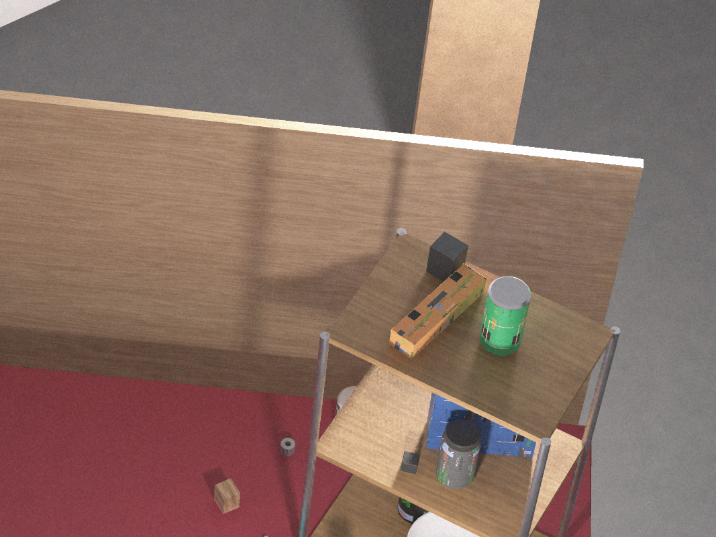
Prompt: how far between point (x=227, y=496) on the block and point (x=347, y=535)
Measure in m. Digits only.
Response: 0.22

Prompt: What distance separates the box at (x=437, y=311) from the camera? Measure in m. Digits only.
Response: 3.66

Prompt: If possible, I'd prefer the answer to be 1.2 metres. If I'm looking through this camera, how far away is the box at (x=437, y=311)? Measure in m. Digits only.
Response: 3.66

